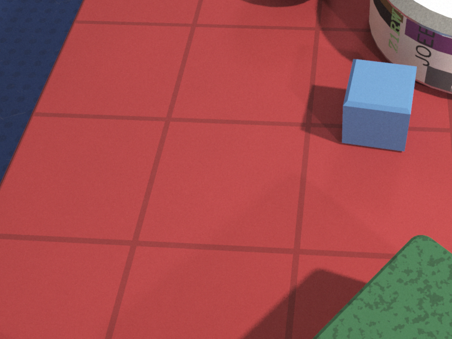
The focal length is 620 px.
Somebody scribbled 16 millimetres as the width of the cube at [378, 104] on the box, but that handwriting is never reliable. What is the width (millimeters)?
Approximately 22 millimetres
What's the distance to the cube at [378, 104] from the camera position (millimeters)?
Approximately 203 millimetres
